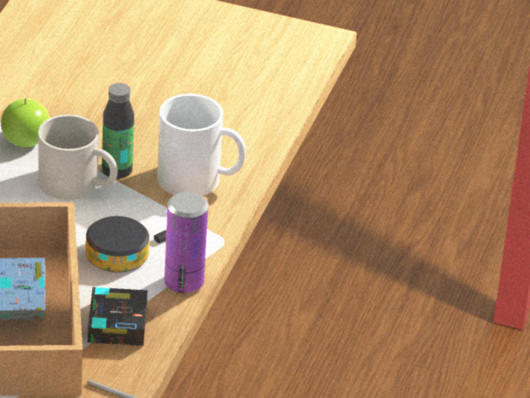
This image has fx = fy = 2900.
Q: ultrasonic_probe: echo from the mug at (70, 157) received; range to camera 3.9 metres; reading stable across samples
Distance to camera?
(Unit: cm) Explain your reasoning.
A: Depth = 390.0 cm (as stated)
Answer: 390.0 cm
